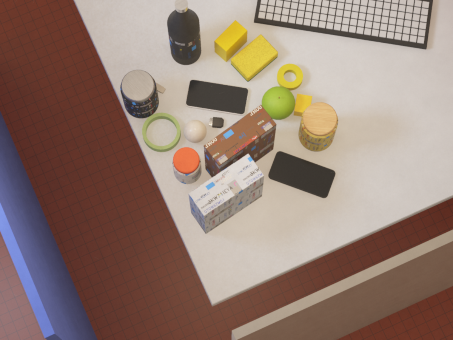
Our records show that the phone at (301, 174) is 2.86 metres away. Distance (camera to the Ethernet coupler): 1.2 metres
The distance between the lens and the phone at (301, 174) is 2.86 metres.
